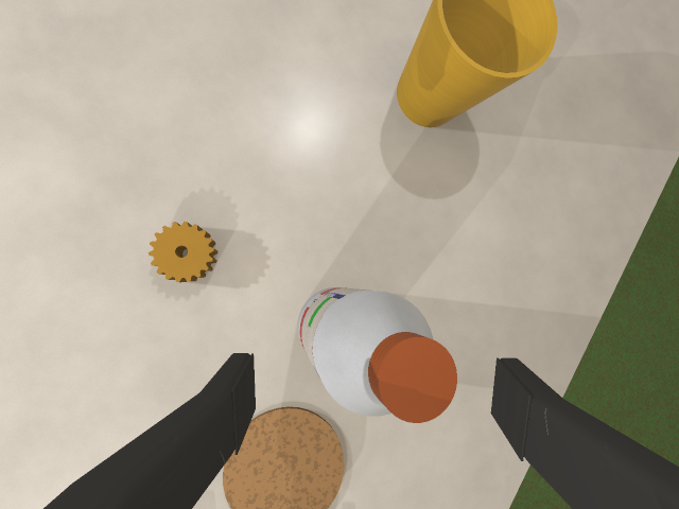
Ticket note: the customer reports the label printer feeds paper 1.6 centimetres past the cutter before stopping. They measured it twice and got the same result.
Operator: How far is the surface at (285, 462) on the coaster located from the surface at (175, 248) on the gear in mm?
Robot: 174 millimetres
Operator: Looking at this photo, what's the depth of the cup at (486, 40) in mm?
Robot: 269 millimetres
